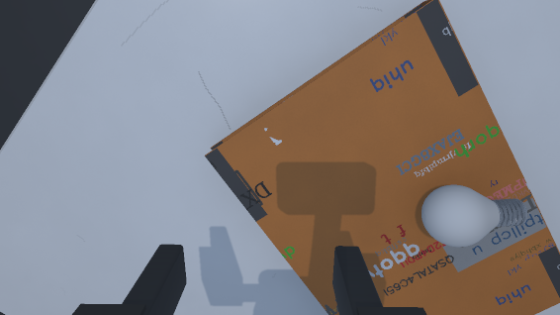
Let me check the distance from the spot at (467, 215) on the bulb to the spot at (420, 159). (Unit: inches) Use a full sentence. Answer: The direct distance between the spot at (467, 215) on the bulb and the spot at (420, 159) works out to 1.4 inches.
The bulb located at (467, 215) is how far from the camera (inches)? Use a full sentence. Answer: Measured from the camera, the bulb located at (467, 215) is 6 inches away.
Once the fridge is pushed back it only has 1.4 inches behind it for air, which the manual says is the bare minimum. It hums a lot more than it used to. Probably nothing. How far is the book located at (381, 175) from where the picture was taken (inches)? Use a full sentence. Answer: Seen from the camera, the book located at (381, 175) lies at a depth of 7 inches.
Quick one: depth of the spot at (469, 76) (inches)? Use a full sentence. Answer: The camera sees the spot at (469, 76) at a depth of 6.4 inches.
